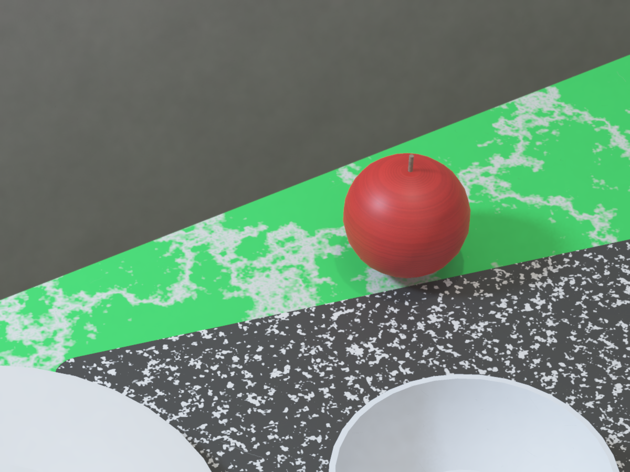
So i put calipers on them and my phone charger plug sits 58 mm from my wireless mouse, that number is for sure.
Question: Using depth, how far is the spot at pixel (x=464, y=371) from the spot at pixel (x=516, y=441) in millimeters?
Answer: Approximately 69 mm

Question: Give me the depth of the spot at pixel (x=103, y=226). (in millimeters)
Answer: Approximately 1618 mm

